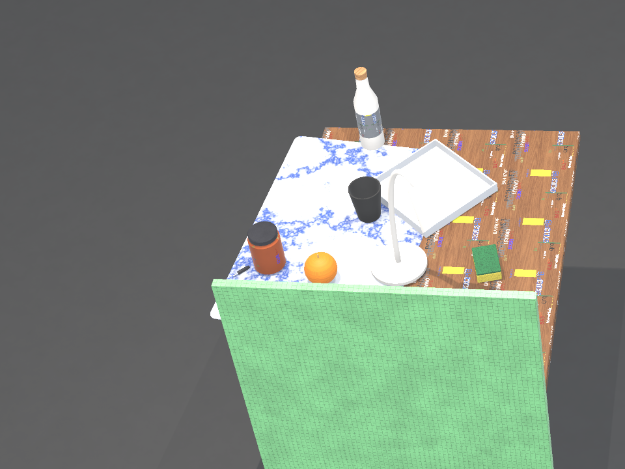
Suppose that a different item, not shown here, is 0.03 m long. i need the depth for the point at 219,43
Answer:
about 5.69 m
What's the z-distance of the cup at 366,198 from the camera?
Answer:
about 3.97 m
